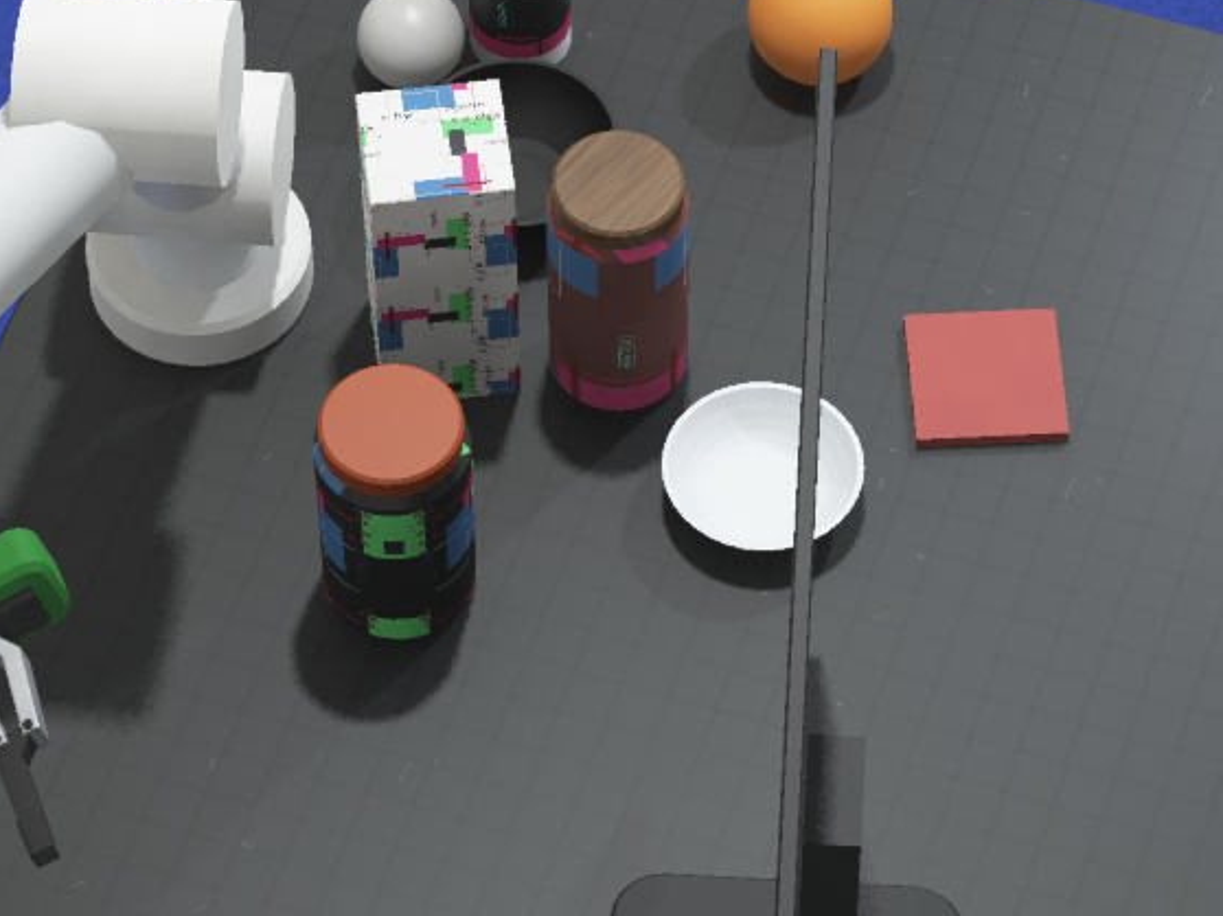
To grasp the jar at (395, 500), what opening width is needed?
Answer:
About 0.07 m
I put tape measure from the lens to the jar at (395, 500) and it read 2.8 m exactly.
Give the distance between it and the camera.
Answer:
2.8 m
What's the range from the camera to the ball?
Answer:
About 3.06 m
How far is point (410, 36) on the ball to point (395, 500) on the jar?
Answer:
About 0.35 m
